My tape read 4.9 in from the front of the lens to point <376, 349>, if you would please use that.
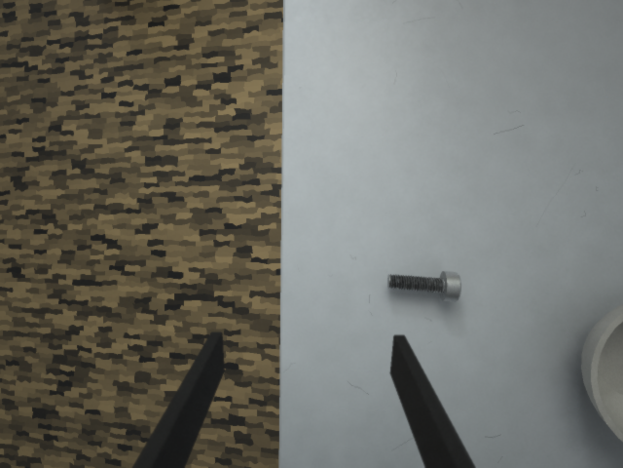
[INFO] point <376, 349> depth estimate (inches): 4.9
